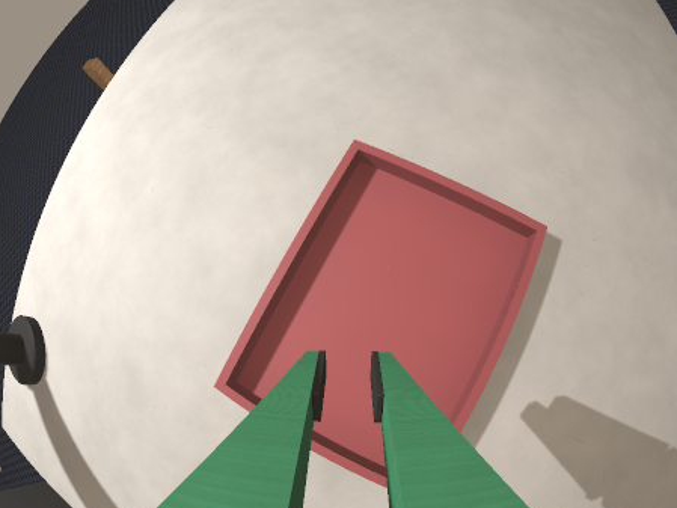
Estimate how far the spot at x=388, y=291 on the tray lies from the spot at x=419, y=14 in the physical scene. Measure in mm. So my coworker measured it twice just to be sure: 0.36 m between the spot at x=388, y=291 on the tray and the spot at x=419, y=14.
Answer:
360
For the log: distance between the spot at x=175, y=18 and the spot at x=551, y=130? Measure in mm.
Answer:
605
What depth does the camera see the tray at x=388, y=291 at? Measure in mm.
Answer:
259
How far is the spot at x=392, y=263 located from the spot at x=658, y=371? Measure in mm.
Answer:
297
